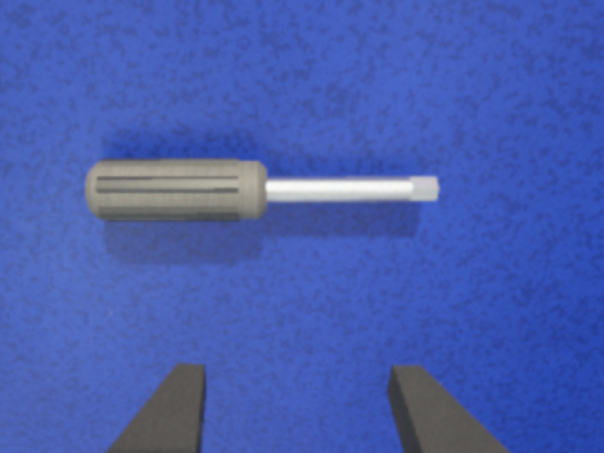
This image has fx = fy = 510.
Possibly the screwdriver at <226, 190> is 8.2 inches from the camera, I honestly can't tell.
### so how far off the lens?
6.9 inches

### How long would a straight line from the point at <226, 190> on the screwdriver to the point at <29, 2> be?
3.5 inches

